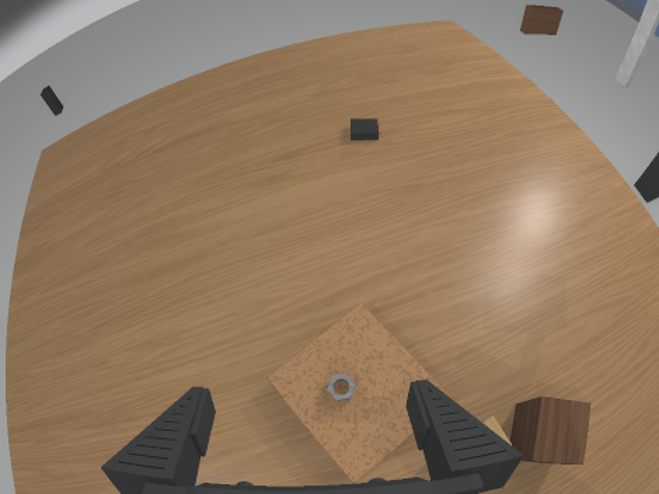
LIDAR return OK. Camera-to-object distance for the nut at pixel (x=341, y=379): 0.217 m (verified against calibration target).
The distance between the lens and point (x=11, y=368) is 0.255 m.
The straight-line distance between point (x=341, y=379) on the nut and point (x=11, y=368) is 0.357 m.
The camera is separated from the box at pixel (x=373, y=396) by 0.215 m.
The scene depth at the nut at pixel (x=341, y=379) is 0.217 m.
